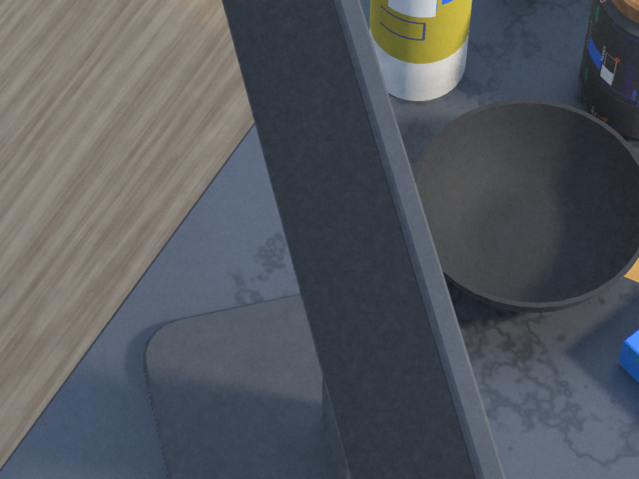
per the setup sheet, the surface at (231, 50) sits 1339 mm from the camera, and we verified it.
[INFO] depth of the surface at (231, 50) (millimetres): 1339
